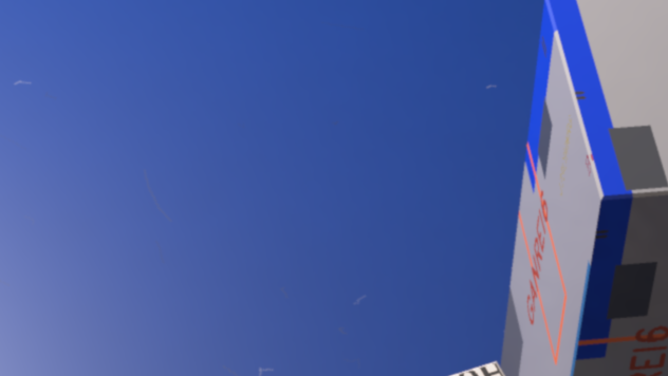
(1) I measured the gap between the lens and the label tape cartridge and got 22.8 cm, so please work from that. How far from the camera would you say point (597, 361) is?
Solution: 65.3 cm
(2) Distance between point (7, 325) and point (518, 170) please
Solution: 20.7 cm
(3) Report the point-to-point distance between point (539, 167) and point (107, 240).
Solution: 24 cm
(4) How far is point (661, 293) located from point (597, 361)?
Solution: 3.2 cm
